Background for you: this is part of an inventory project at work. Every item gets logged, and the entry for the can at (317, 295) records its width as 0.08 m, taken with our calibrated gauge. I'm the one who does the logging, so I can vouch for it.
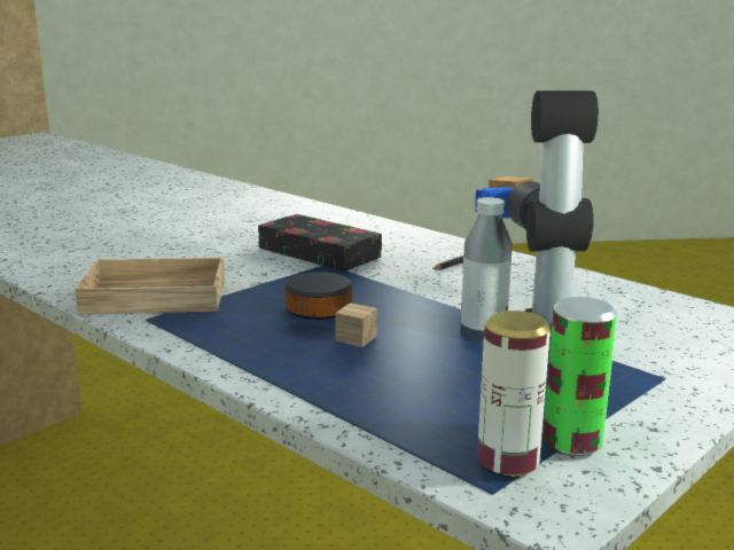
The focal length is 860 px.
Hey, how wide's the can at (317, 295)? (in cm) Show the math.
Actual span = 8.0 cm, as given
Answer: 8.0 cm
